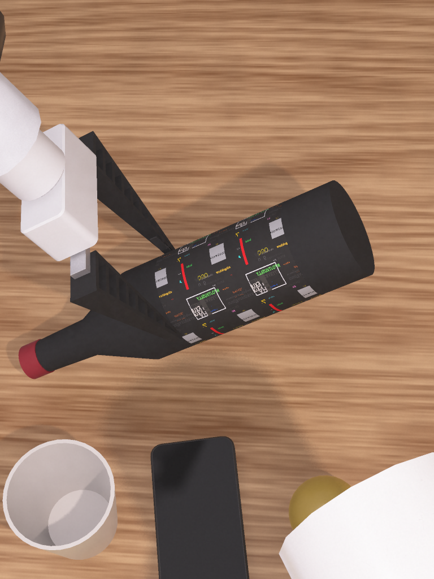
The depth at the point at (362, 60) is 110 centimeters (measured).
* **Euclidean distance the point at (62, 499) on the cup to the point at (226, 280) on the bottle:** 25 centimeters
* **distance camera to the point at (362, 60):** 110 centimeters
